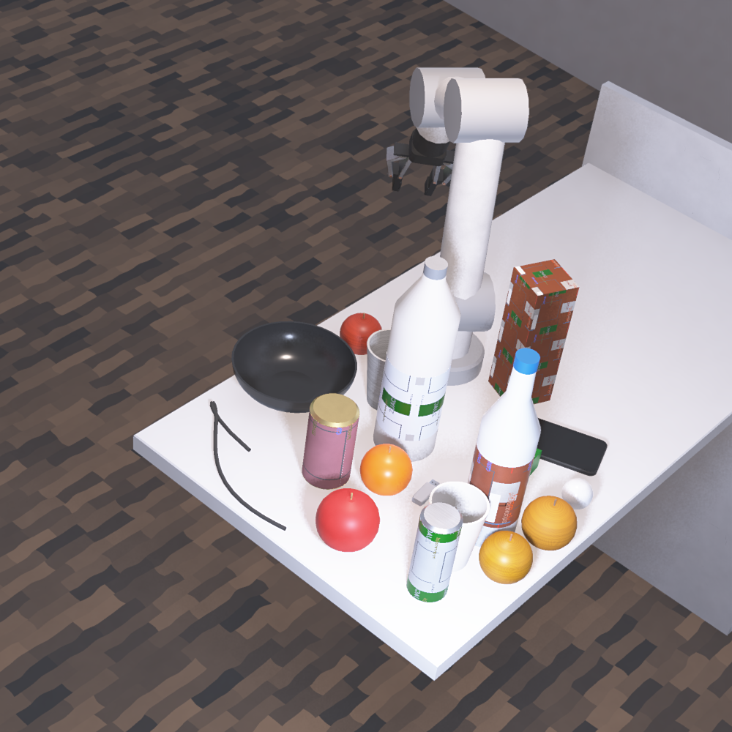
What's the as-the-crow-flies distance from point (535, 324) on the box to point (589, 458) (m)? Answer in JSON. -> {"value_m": 0.21}
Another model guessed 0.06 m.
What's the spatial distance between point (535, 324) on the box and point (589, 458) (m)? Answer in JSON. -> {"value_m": 0.21}
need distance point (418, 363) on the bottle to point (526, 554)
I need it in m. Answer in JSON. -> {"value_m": 0.29}
